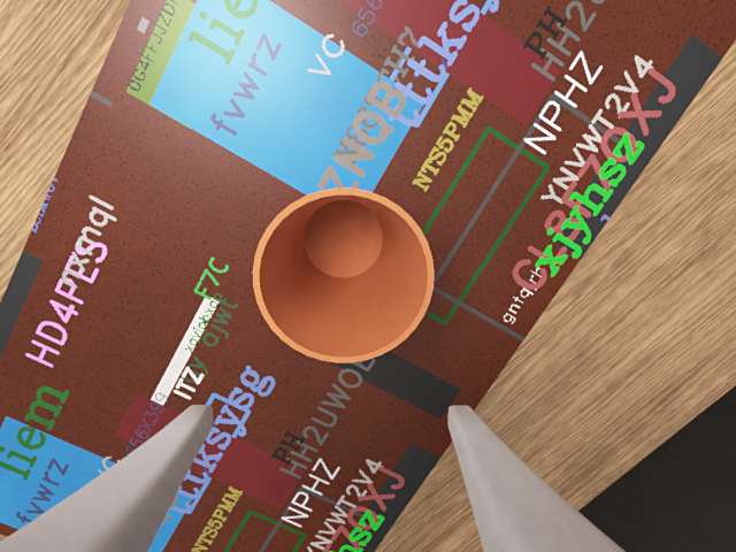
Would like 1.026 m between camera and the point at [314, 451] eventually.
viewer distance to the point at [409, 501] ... 0.384 m
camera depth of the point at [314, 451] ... 0.364 m
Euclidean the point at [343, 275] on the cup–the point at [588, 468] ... 0.259 m
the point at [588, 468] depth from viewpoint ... 0.385 m
